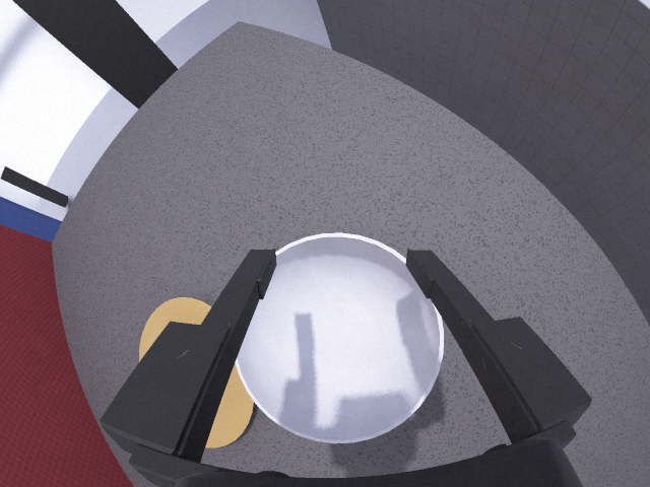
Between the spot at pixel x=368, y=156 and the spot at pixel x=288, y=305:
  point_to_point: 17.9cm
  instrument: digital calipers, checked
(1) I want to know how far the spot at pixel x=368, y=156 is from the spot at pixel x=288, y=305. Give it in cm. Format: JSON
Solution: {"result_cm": 17.9}
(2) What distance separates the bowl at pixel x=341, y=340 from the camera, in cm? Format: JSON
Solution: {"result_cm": 23.7}
